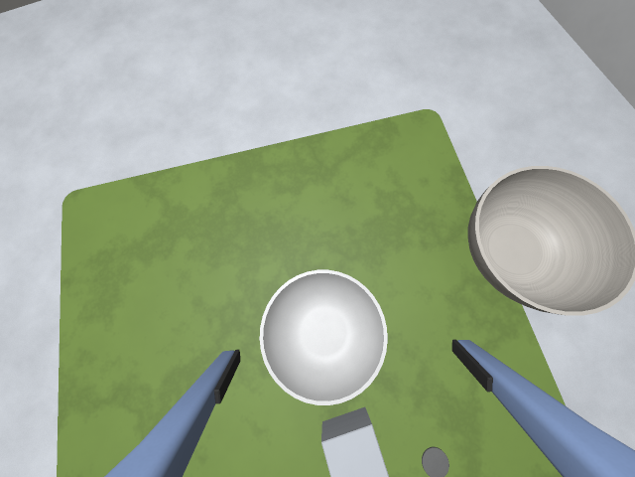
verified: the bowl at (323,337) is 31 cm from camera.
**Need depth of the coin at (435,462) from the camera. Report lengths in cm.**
Approx. 27.6 centimeters.

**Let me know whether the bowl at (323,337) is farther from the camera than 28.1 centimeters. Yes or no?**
Yes.

